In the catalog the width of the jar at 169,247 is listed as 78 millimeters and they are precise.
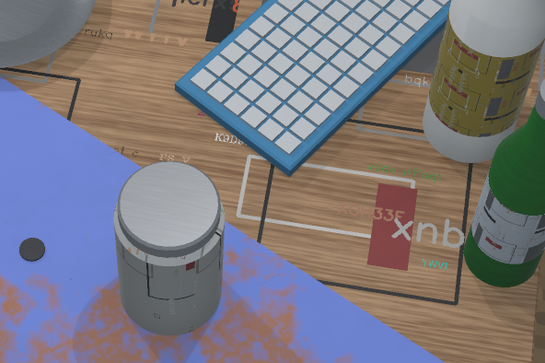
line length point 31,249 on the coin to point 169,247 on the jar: 194 millimeters
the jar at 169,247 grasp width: 78 millimeters
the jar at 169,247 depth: 1074 millimeters
